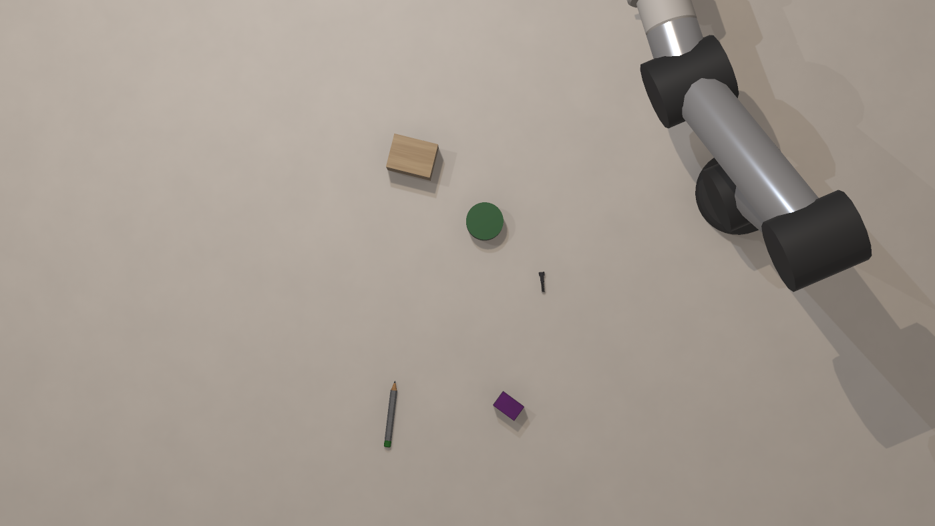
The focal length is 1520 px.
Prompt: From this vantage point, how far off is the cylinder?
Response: Approximately 196 cm

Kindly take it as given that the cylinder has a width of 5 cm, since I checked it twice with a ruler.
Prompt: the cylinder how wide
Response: 5 cm

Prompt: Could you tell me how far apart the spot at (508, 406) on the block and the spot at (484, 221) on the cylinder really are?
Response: Approximately 25 cm

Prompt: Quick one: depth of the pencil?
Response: Approximately 207 cm

